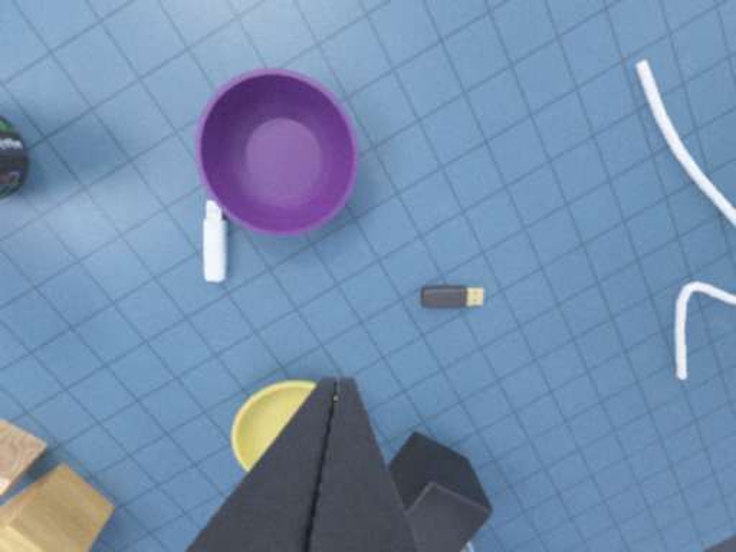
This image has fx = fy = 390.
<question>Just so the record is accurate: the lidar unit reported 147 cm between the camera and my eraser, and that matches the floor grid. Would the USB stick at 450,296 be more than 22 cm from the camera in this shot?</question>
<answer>yes</answer>
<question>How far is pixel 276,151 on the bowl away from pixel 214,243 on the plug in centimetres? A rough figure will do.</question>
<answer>7 cm</answer>
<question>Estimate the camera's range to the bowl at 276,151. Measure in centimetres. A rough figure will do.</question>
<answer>24 cm</answer>
